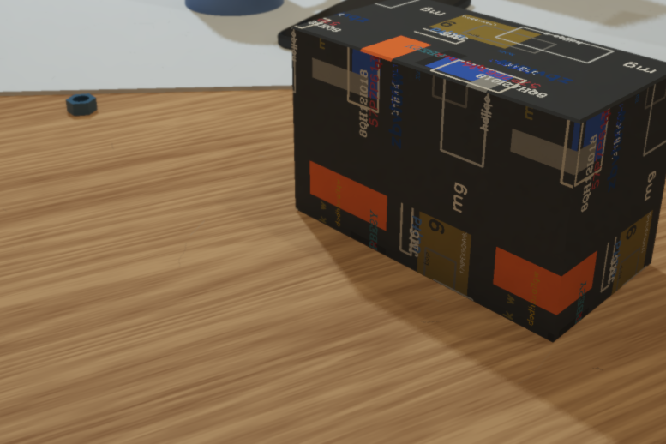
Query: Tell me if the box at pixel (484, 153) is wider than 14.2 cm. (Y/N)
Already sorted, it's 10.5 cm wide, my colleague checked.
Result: N
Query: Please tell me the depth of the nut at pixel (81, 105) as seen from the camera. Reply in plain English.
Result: Depth: 33.4 cm.
